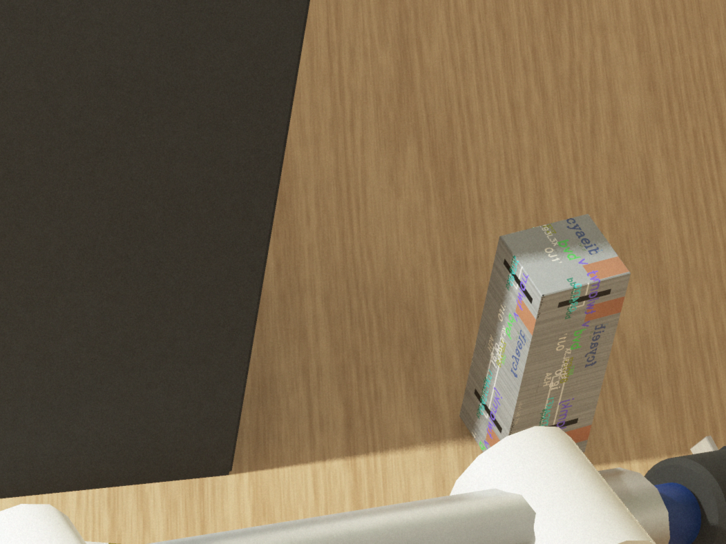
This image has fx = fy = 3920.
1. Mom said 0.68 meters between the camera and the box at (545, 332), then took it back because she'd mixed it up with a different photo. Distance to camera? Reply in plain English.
The range from the camera to the box at (545, 332) is 2.76 meters.
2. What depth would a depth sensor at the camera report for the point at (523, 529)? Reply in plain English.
The camera is separated from the point at (523, 529) by 2.33 meters.
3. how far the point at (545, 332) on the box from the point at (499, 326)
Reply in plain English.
From the point at (545, 332) on the box to the point at (499, 326) it is 0.05 meters.
